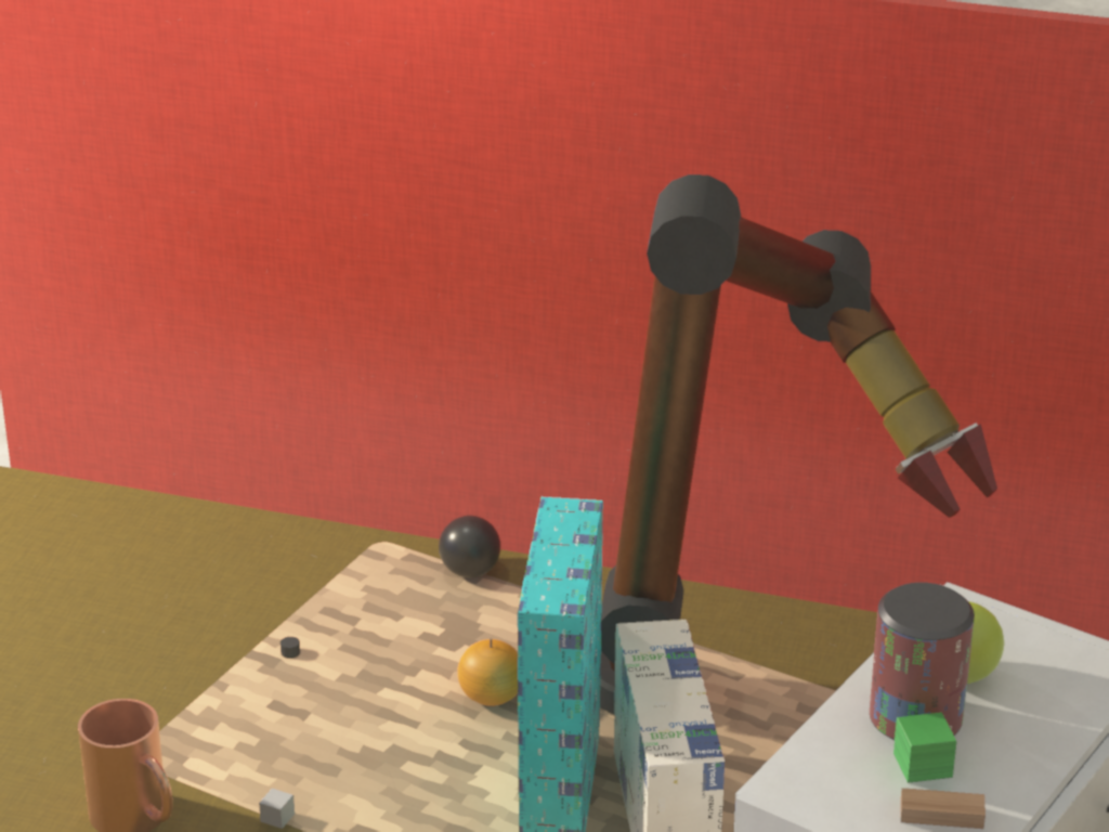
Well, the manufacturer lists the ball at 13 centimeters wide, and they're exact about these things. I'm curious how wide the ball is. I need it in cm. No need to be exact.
13

